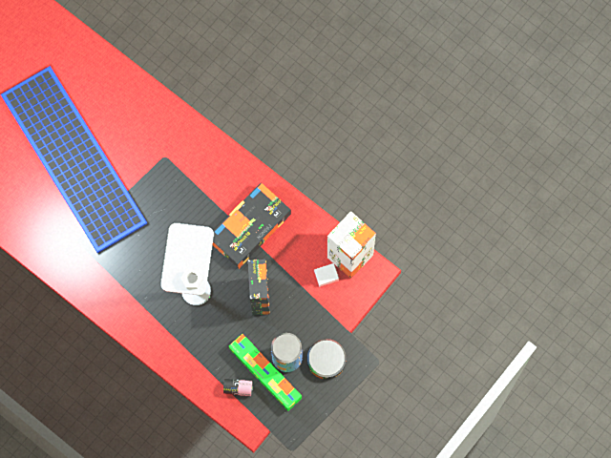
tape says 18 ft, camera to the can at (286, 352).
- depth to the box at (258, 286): 17.9 ft
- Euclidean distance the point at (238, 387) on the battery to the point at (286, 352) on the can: 0.7 ft
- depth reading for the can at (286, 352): 18 ft
